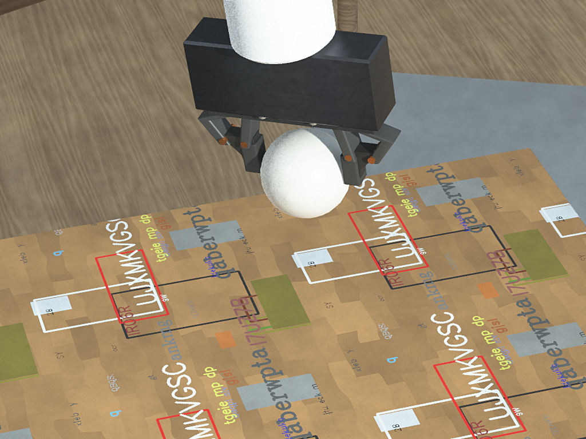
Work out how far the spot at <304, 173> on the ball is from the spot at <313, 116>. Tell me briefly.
About 0.04 m, straight-line.
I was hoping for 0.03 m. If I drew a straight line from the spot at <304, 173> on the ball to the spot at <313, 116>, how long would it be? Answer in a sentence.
It's about 0.04 m.
